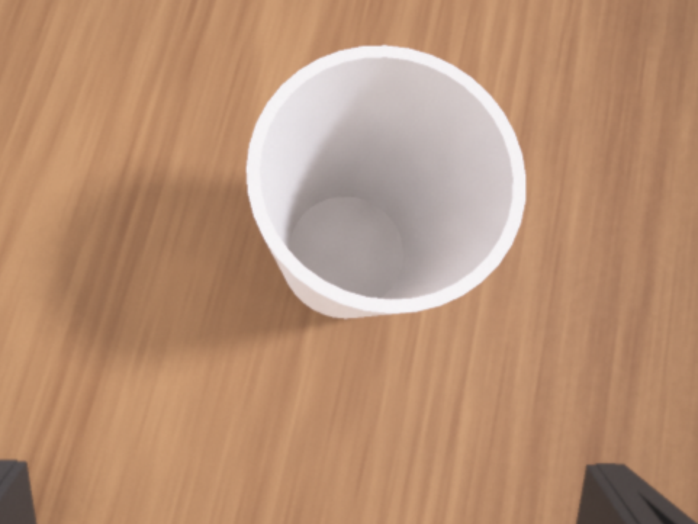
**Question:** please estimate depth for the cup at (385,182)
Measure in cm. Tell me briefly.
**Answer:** Maybe 21.9 centimetres.

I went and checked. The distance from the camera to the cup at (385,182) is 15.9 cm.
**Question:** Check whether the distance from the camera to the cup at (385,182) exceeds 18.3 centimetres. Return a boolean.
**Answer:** false

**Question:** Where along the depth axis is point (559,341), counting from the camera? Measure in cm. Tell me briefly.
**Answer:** 17.2 centimetres.

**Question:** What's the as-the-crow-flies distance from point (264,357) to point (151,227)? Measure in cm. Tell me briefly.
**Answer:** It comes to 4.5 centimetres.

